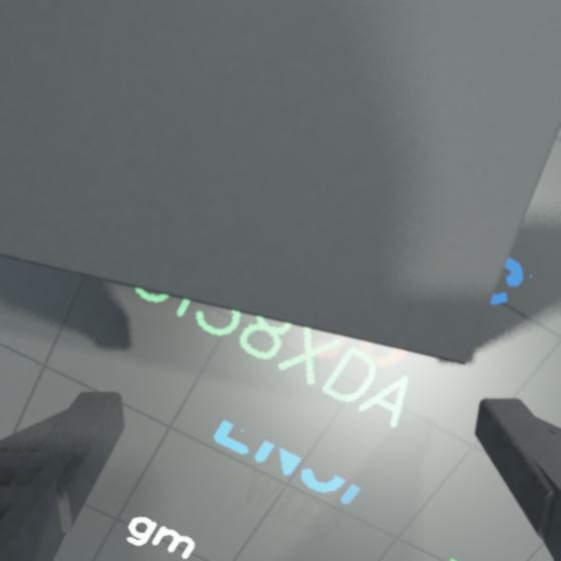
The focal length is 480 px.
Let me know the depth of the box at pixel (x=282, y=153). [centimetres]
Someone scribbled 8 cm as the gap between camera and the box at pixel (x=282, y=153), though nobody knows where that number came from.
6.9cm
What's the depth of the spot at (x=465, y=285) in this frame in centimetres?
7.4cm
